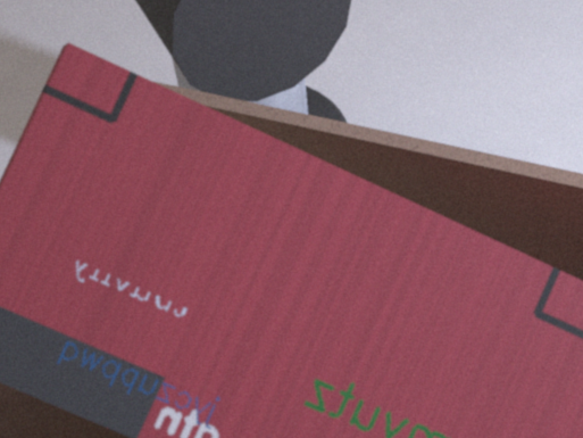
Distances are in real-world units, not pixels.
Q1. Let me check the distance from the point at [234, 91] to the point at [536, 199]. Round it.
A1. 18cm or so.

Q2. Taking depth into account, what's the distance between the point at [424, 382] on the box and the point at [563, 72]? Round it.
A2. roughly 54cm

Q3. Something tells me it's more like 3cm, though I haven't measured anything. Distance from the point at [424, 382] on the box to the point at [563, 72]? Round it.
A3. Around 54cm.

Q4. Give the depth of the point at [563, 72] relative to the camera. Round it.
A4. About 63cm.

